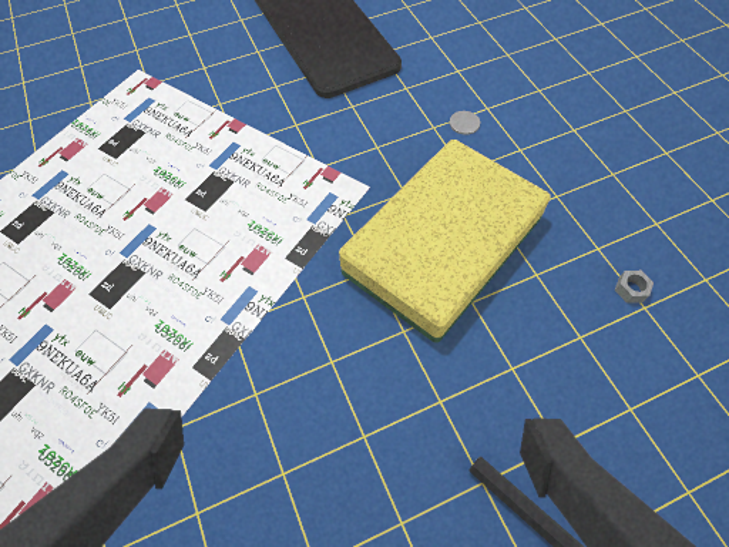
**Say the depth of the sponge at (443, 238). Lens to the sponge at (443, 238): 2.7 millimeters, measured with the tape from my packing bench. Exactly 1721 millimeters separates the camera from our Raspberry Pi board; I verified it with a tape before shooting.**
It looks closer to 289 millimeters, so I'd double-check that 2.7 millimeters.

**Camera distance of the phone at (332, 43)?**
Close to 396 millimeters.

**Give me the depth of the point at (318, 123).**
Estimated at 368 millimeters.

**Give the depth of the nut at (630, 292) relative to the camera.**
Approximately 288 millimeters.

